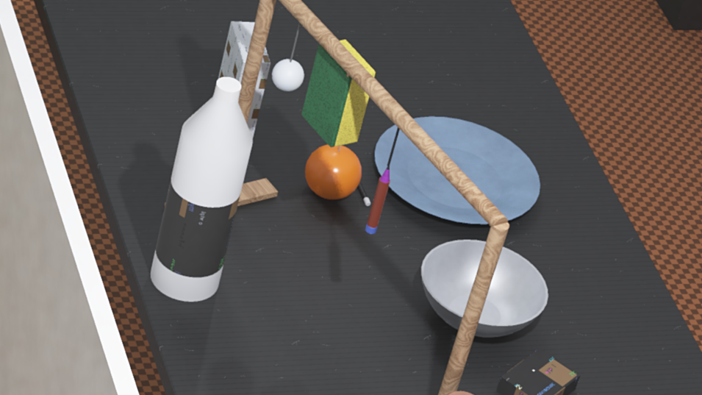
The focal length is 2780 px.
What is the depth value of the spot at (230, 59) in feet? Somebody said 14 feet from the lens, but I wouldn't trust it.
The spot at (230, 59) sits about 12.1 feet away.
